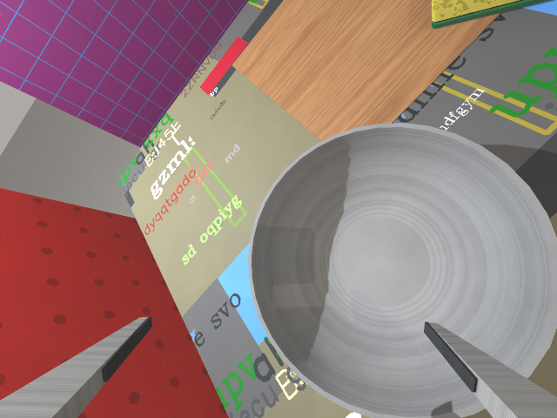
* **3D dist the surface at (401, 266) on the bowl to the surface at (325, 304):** 6.5cm
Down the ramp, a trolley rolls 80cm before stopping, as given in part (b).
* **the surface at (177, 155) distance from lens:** 36.8cm
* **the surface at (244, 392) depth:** 23.7cm
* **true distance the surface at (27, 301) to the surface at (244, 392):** 23.8cm
